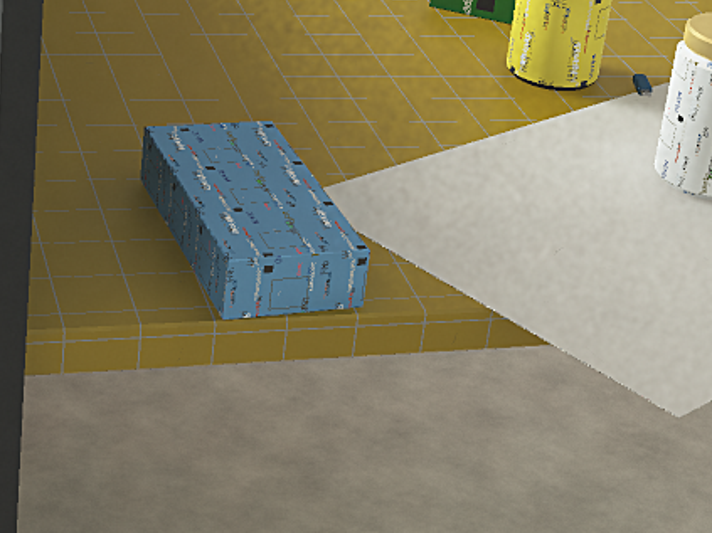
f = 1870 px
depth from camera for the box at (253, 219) 43.6 inches
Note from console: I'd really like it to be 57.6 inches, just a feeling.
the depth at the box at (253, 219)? 43.6 inches
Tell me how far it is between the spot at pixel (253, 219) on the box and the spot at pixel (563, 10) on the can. 16.2 inches
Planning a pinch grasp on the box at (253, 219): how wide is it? 3.8 inches
